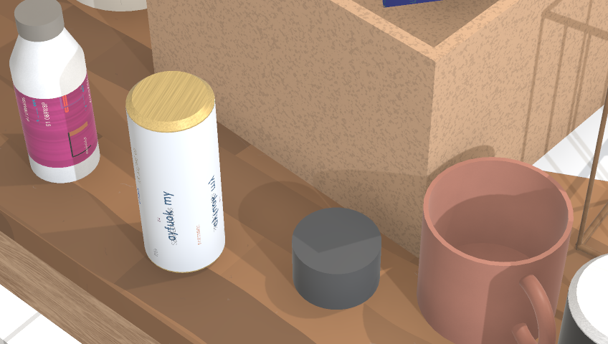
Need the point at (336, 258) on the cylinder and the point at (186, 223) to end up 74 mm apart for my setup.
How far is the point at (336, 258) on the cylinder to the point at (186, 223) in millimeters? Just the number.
96
